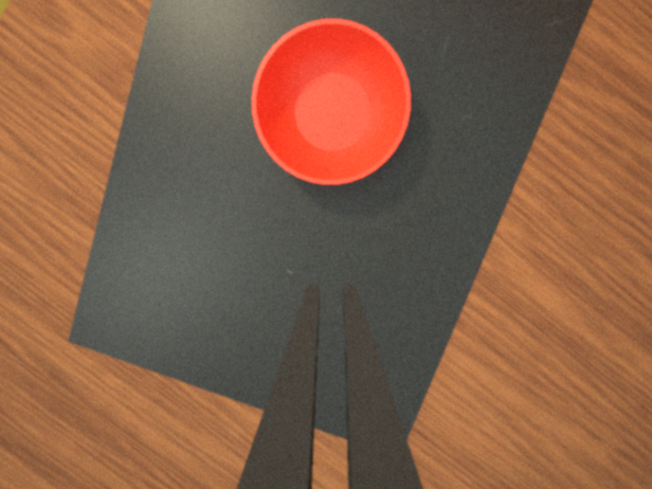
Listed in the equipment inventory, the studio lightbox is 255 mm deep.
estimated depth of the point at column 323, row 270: 338 mm
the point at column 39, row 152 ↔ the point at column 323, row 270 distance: 265 mm
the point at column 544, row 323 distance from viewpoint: 334 mm
